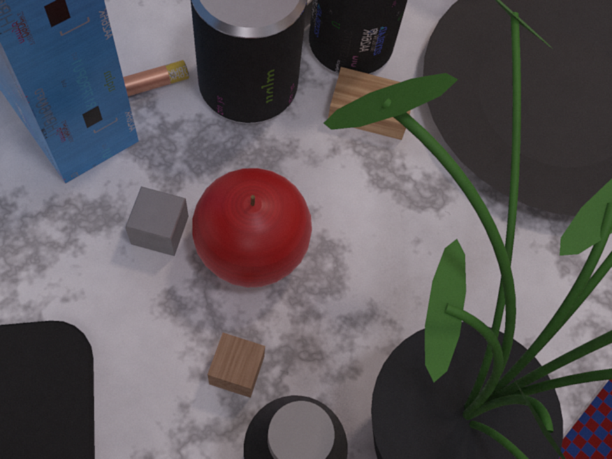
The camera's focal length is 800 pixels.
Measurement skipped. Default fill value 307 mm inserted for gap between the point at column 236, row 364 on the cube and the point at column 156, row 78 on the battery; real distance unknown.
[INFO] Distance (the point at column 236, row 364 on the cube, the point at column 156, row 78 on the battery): 223 mm.
